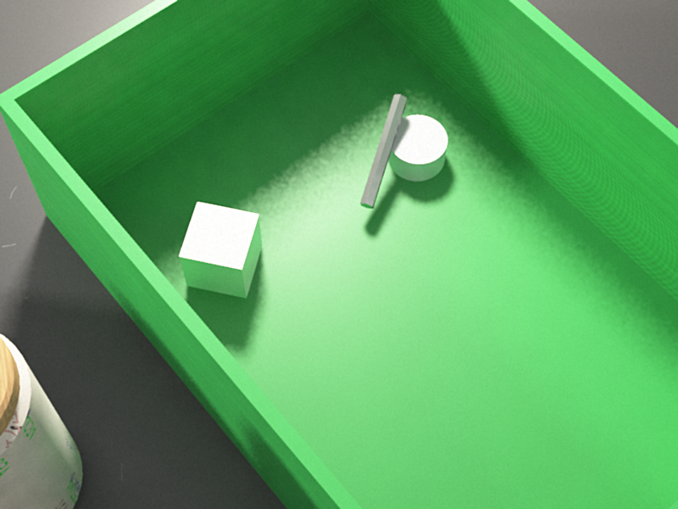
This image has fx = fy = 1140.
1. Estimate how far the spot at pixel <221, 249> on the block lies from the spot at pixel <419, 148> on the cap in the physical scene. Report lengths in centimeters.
About 14.1 centimetres
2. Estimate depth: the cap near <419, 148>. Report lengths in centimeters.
About 69.5 centimetres
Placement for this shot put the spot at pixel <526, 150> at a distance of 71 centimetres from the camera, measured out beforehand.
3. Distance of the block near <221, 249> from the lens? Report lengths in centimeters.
About 64.6 centimetres
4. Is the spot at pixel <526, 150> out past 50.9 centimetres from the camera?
Yes
